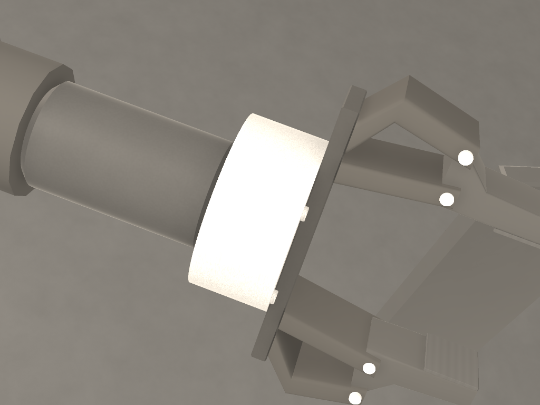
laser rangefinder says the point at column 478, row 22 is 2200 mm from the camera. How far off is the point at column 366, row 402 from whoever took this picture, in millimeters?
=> 1510 mm
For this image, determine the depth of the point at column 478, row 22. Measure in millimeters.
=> 2200 mm
